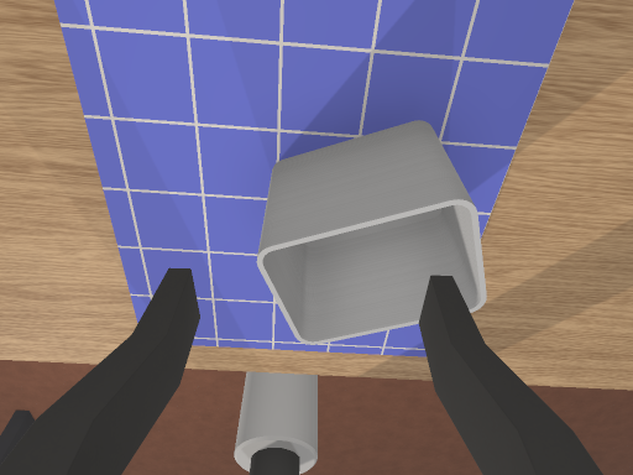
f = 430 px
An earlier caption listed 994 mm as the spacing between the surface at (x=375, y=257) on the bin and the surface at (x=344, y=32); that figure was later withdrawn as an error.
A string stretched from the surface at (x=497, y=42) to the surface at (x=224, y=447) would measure 2155 mm.
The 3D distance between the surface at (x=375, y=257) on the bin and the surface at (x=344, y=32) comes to 133 mm.
